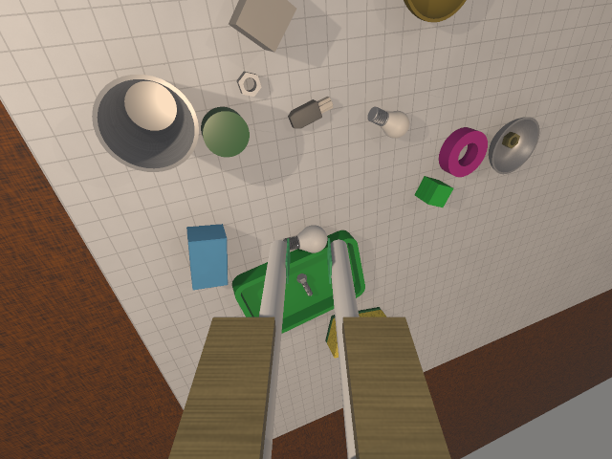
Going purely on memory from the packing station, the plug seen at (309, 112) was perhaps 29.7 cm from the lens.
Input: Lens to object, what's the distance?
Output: Roughly 33.4 cm.
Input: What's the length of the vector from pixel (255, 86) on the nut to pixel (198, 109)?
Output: Roughly 5.9 cm.
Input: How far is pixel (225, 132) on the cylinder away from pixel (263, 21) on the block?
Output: Roughly 9.8 cm.
